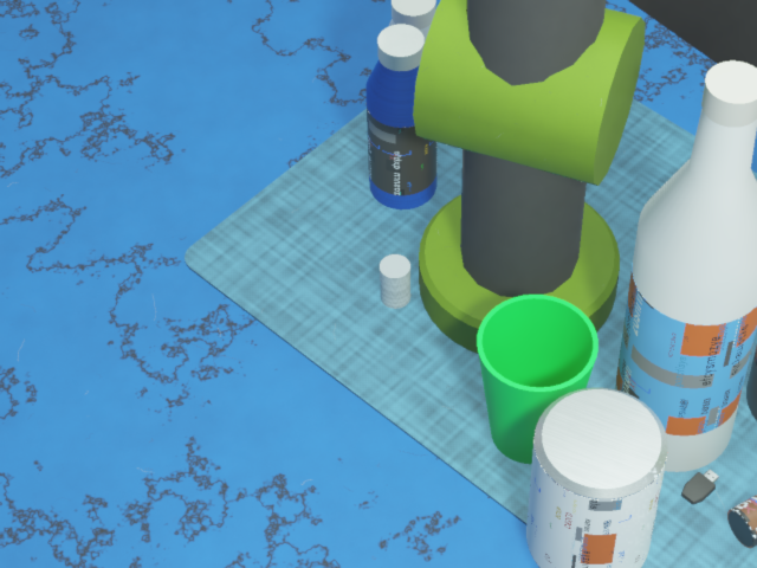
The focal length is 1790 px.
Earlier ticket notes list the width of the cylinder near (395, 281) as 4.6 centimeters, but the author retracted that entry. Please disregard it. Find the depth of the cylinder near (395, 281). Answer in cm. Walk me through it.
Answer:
Actual size ≈ 1.9 cm
Edge pixels: (380, 281), (409, 281)
Size in pixels = 409 − 380 = 29 px
Distance = focal length × actual size / size in pixels = 1790 × 1.9 / 29 = 117.3 cm
